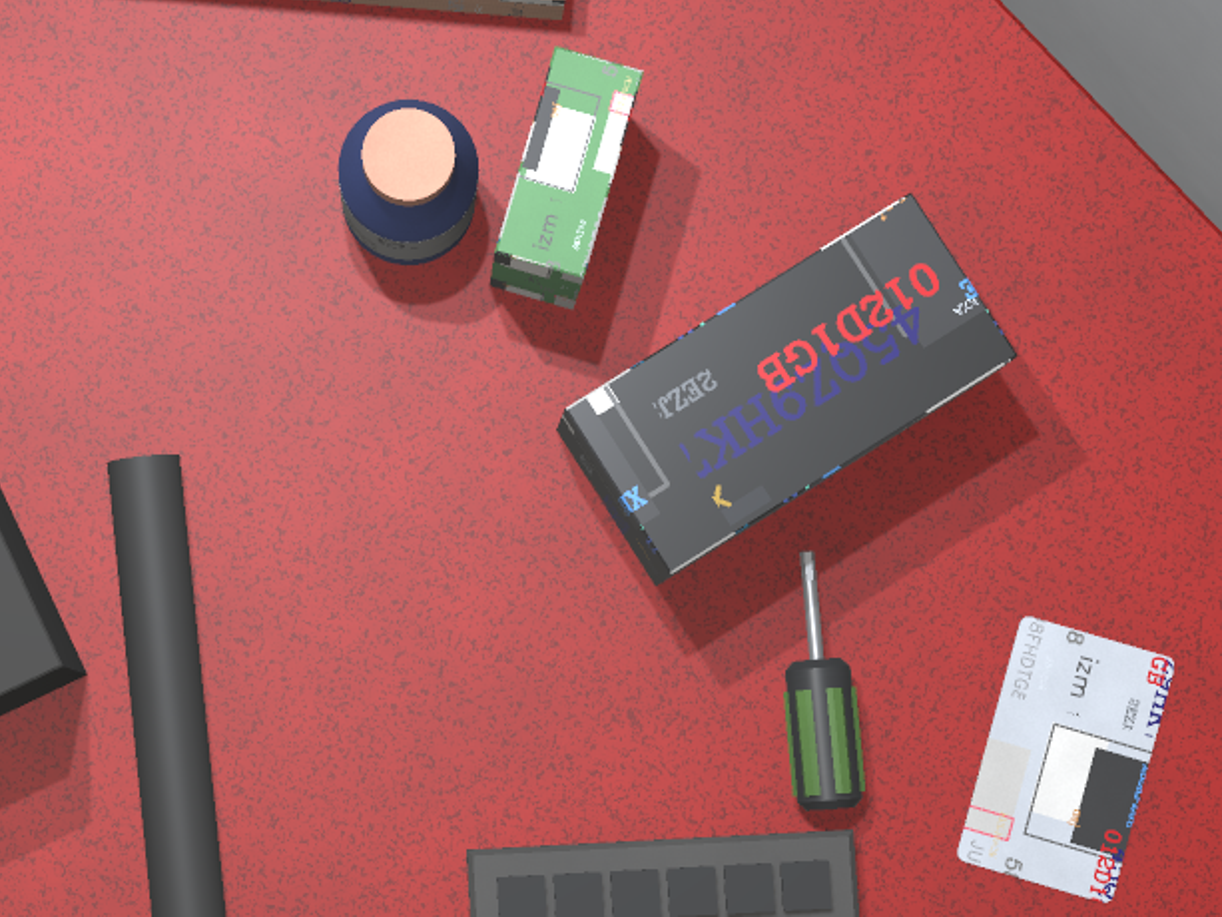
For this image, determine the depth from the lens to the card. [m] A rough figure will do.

1.3 m

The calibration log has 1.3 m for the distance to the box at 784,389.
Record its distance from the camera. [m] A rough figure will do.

1.3 m

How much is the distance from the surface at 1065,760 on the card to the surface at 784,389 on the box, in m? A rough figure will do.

0.2 m

